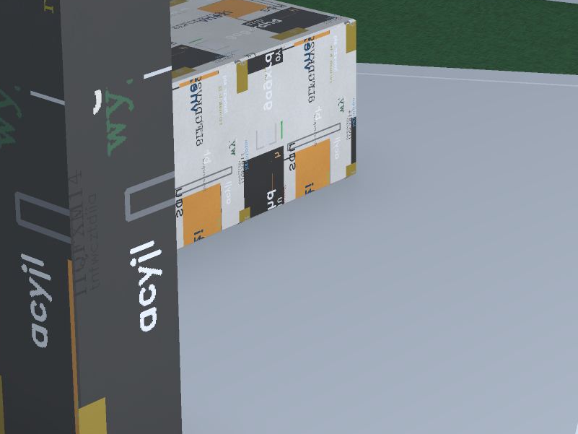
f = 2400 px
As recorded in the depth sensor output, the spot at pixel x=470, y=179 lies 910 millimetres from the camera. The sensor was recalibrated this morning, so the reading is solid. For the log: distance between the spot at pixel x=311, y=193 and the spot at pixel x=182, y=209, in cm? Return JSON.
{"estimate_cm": 7.1}
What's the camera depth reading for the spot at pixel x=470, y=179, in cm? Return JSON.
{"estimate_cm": 91}
